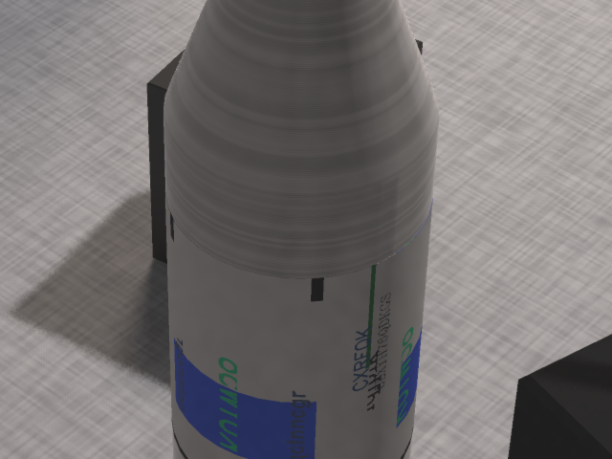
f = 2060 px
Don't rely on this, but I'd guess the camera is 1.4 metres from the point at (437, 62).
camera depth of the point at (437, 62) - 0.69 metres
